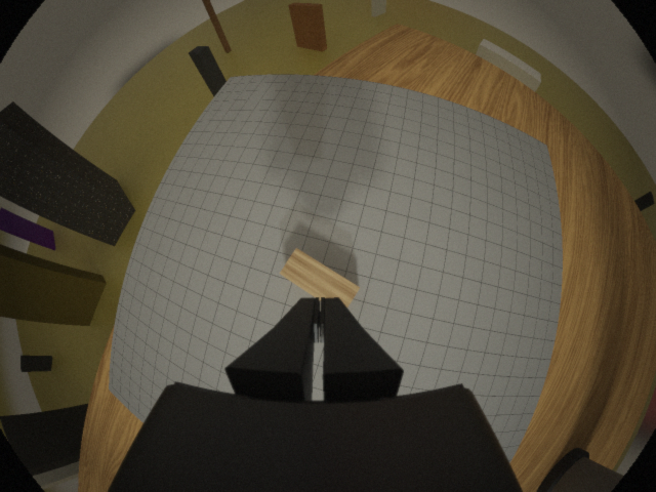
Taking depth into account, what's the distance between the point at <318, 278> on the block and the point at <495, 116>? 27.8 cm.
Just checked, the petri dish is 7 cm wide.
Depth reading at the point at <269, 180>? 19.5 cm.
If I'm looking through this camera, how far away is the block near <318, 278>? 15.2 cm.
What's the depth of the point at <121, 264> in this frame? 117.5 cm.
